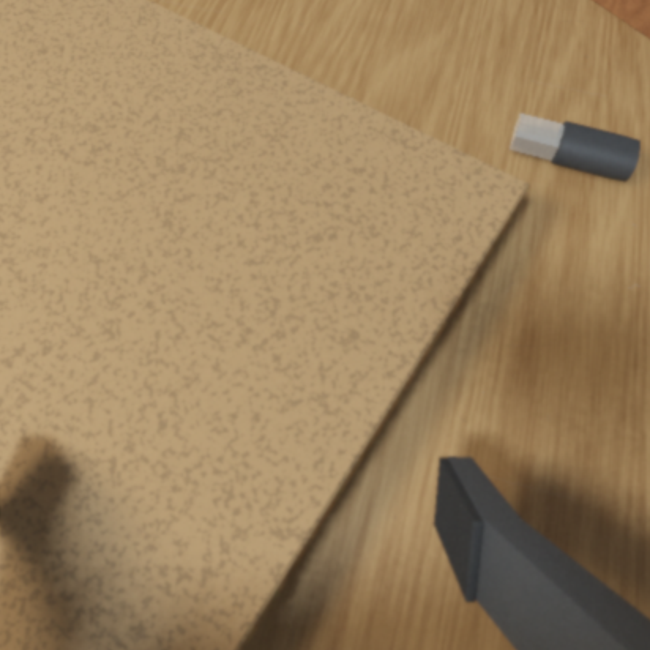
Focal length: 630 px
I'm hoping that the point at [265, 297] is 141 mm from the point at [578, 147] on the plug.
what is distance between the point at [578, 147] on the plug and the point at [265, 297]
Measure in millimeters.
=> 122 mm
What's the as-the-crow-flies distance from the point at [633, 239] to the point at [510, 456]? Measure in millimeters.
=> 89 mm
